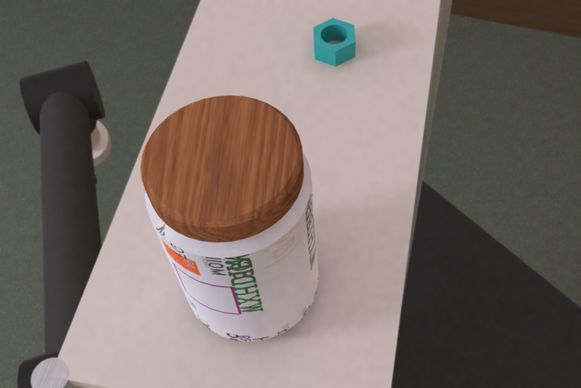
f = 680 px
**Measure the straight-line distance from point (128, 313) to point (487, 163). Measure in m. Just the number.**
1.986

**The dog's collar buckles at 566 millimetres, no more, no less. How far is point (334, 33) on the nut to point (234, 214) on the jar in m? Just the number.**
0.227

